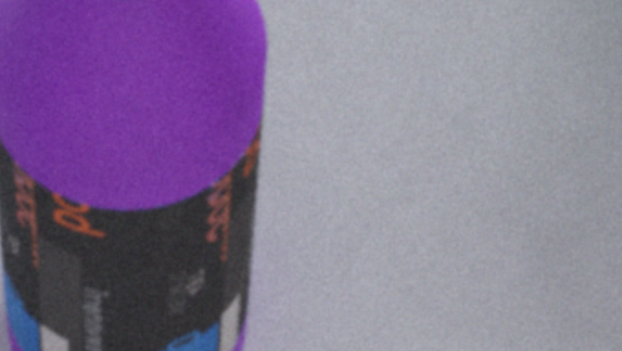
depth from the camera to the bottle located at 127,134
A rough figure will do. 0.55 metres
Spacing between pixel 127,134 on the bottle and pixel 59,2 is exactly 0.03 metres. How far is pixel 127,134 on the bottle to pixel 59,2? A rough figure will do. 0.03 metres
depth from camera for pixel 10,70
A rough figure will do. 0.58 metres
